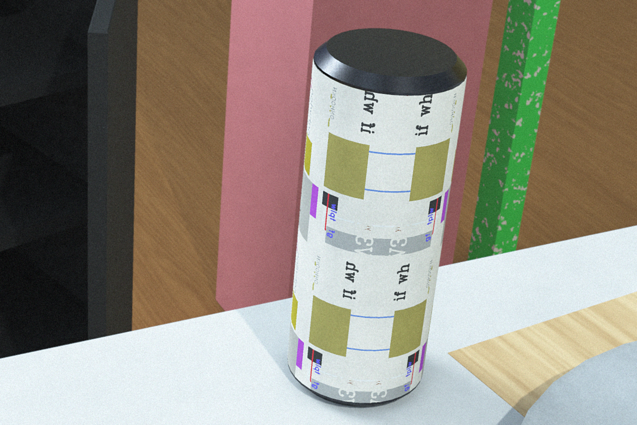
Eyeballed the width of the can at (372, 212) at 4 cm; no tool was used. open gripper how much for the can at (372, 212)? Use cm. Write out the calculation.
Depth ≈ 46.2 cm
Edges: (300, 210), (444, 225)
Size in the image = sqrt((444 - 300)^2 + (225 - 210)^2) = 145 px
Focal length ≈ 1290 px
Actual size = depth * size in the image / focal length = 46.2 * 145 / 1290 = 5.2 cm
